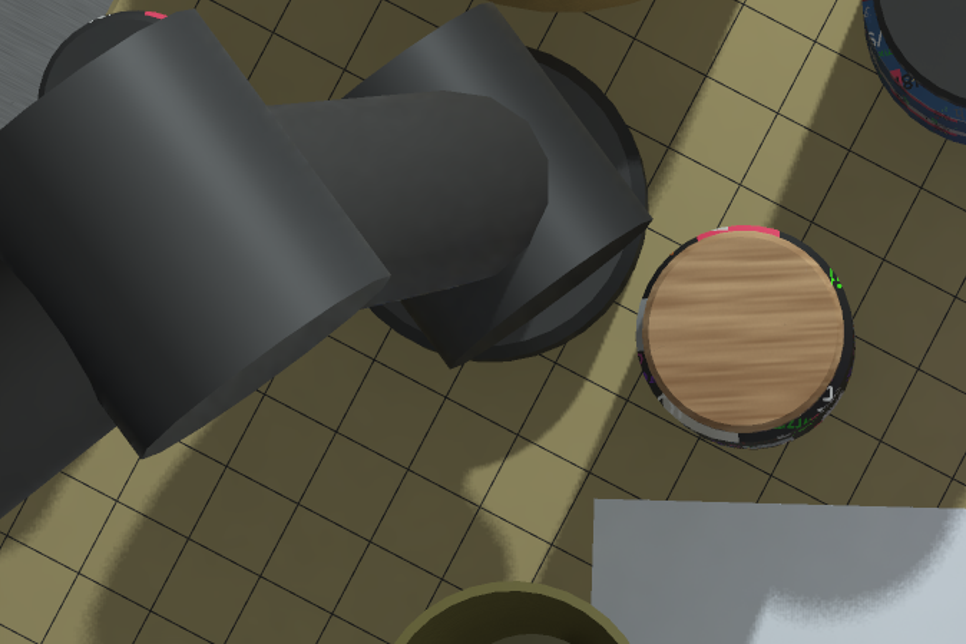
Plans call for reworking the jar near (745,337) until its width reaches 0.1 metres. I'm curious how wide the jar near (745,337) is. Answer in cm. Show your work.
Distance from the camera: about 222.9 cm
Endpoints: (637, 337), (854, 337)
Apparent span = 854 - 637 = 217 px
Focal length: about 7310 px
Actual span = distance from the camera * apparent span / focal length = 222.9 * 217 / 7310 = 6.6 cm
